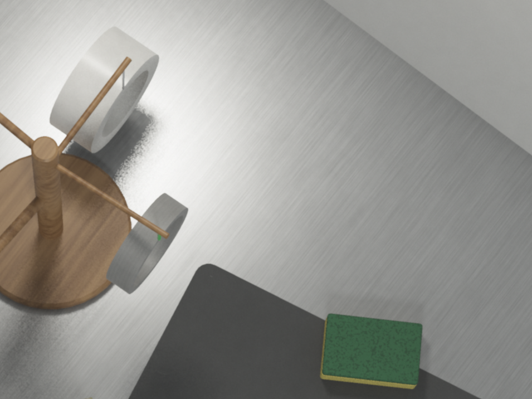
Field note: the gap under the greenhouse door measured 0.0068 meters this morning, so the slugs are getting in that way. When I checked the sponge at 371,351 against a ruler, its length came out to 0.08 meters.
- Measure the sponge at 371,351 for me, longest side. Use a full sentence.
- The longest visible dimension of the sponge at 371,351 is 0.08 meters.
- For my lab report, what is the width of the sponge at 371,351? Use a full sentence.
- The span of the sponge at 371,351 from edge to edge is 0.05 meters.
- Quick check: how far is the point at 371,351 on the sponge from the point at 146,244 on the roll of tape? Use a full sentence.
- Measured point to point, the point at 371,351 on the sponge and the point at 146,244 on the roll of tape are 0.27 meters apart.
